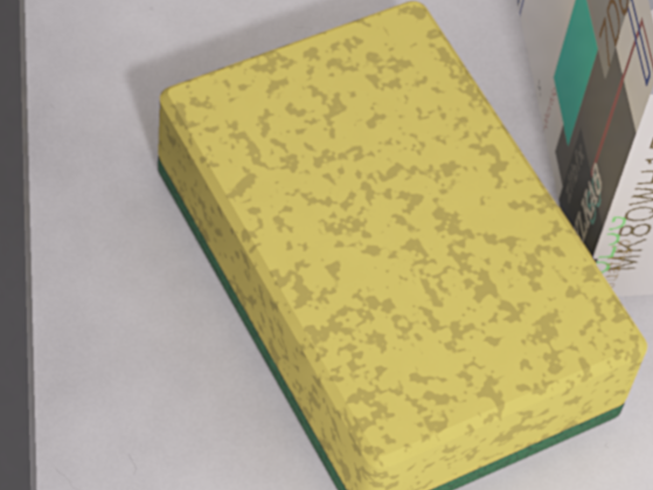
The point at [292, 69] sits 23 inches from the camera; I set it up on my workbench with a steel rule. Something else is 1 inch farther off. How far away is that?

24 inches

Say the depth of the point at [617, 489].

~22.3 inches

